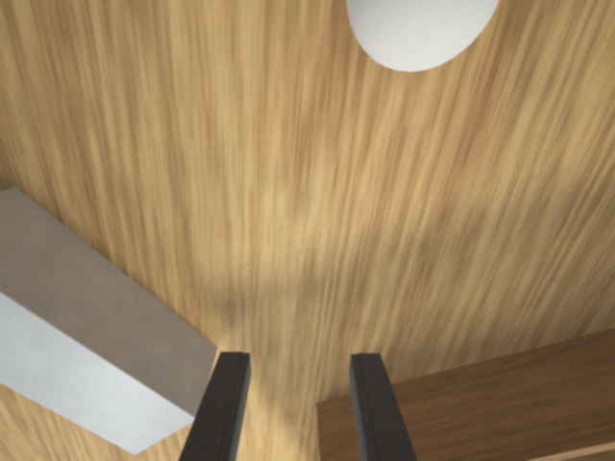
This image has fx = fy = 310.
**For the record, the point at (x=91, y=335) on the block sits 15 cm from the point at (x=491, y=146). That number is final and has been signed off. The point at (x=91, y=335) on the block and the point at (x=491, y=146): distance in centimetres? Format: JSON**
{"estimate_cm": 15}

